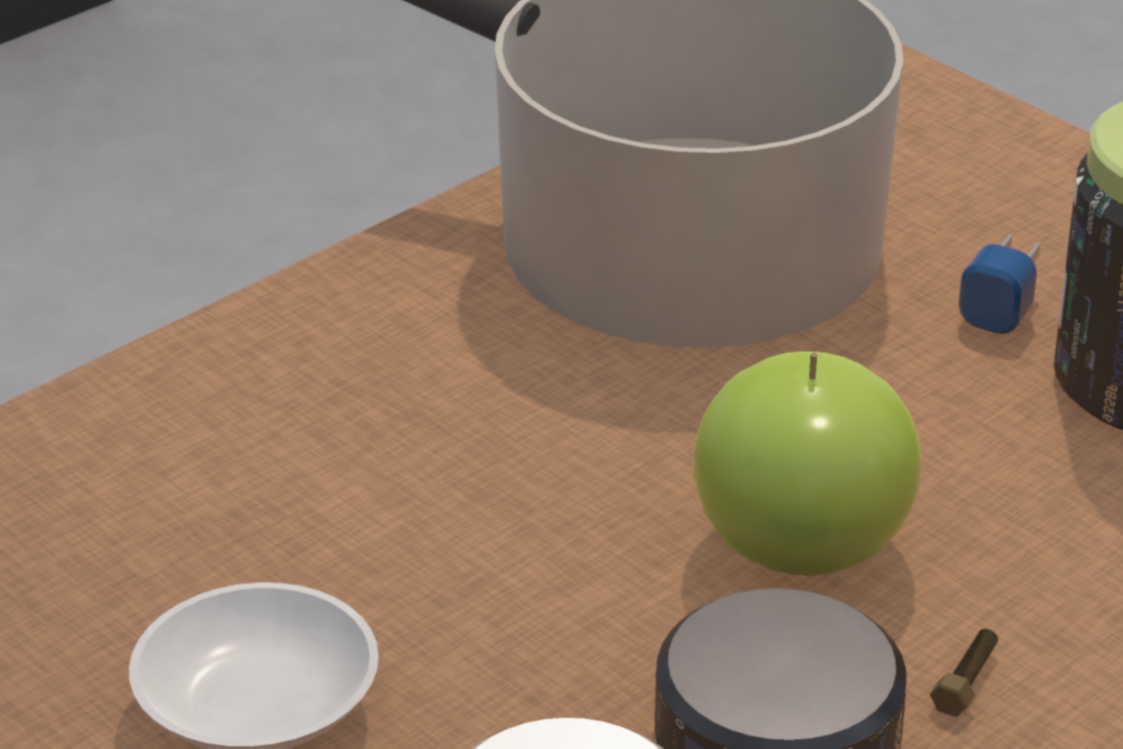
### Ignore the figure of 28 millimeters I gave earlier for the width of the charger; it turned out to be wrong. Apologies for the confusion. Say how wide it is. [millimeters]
31

